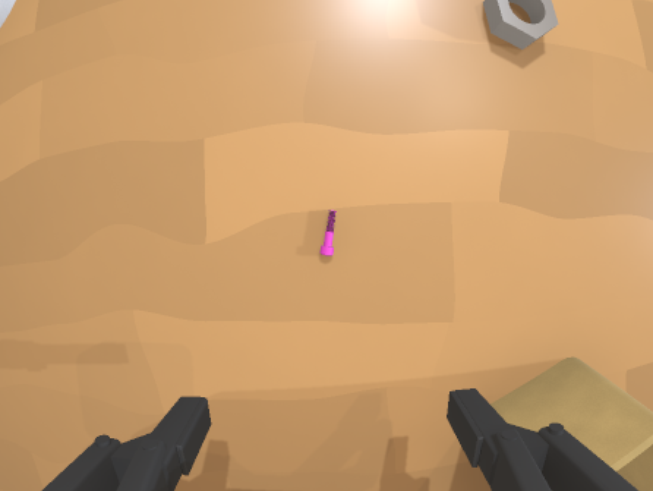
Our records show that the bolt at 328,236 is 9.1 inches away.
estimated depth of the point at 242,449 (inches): 10
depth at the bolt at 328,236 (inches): 9.1
